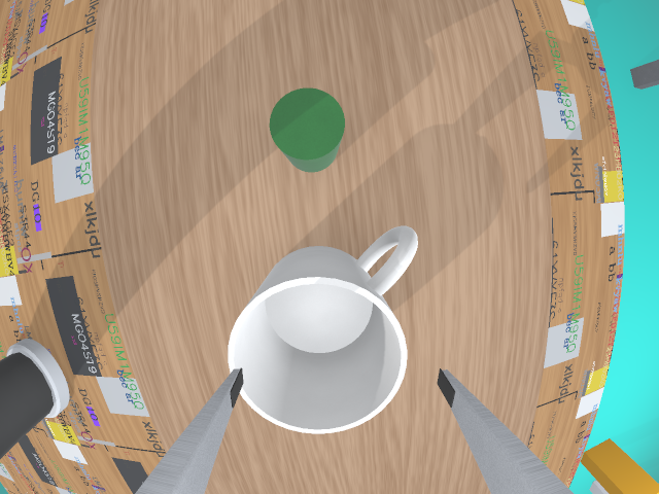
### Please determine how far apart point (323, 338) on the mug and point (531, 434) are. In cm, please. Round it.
around 26 cm

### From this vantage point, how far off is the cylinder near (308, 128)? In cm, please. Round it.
around 15 cm

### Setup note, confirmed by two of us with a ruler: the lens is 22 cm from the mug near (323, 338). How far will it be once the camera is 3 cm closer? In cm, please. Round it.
19 cm

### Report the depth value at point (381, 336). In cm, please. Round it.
around 18 cm

